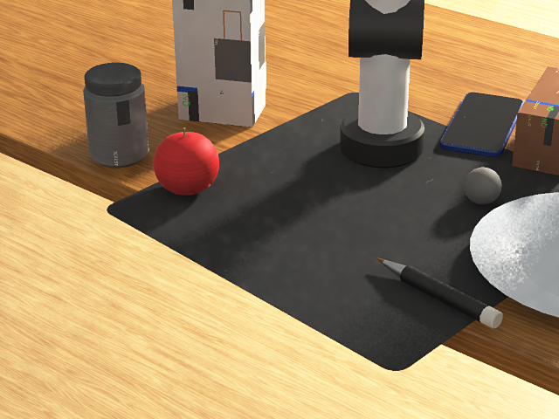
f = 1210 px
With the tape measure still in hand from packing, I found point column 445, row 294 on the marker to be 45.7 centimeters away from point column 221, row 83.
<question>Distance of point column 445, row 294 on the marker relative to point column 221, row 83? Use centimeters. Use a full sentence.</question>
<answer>In the real scene, point column 445, row 294 on the marker and point column 221, row 83 are separated by 45.7 centimeters, point to point.</answer>
